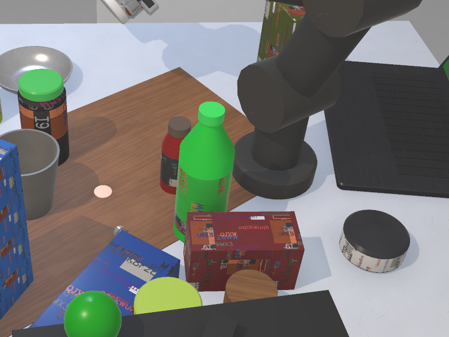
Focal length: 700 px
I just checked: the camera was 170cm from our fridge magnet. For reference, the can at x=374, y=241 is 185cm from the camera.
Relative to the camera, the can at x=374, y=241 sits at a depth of 185cm.
